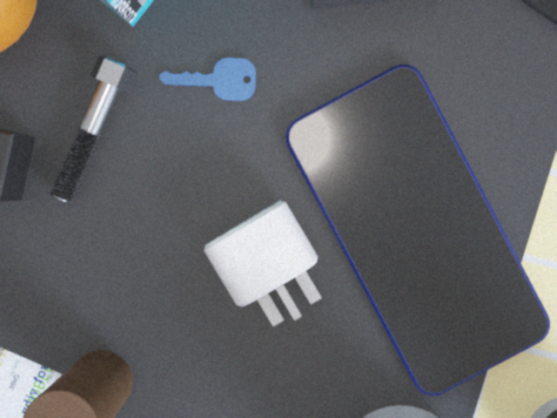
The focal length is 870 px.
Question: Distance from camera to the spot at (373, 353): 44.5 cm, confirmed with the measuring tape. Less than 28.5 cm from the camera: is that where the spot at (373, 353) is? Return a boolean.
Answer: False

